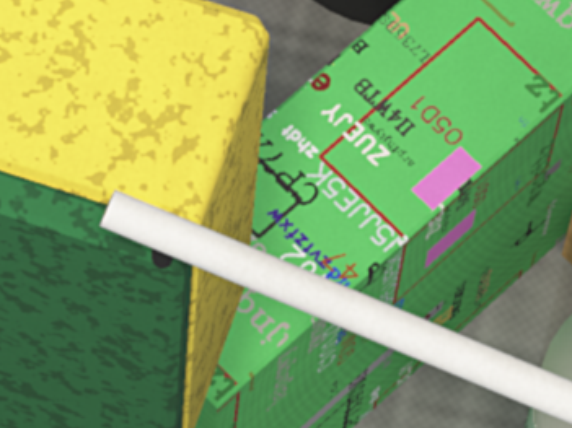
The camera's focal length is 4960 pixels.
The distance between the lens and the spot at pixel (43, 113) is 66.8 centimetres.
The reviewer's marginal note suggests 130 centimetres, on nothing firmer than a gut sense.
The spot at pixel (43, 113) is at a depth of 66.8 centimetres.
